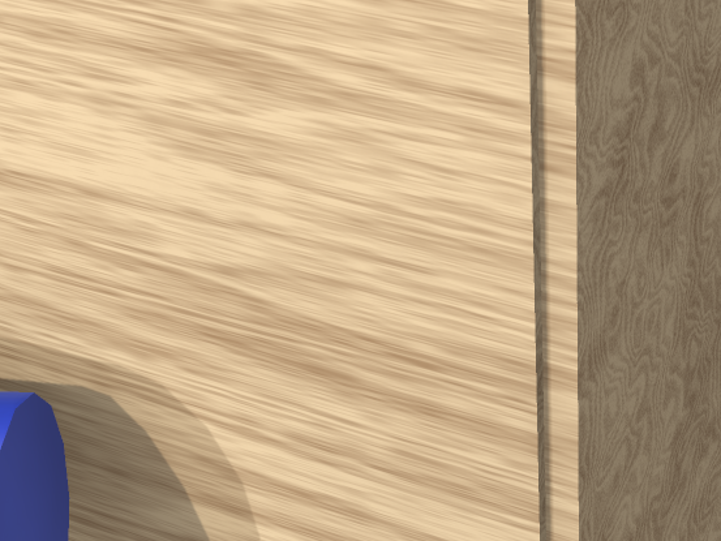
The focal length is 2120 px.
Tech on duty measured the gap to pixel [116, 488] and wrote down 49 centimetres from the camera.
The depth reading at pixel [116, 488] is 49 centimetres.
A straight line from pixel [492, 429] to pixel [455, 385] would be 1 centimetre long.
